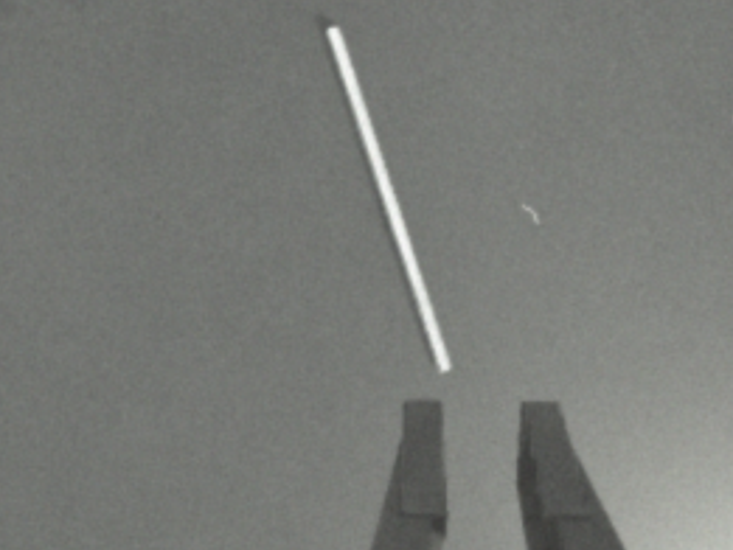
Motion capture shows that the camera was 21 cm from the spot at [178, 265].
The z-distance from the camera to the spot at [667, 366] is 22.2 cm.
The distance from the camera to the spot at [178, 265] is 21 cm.
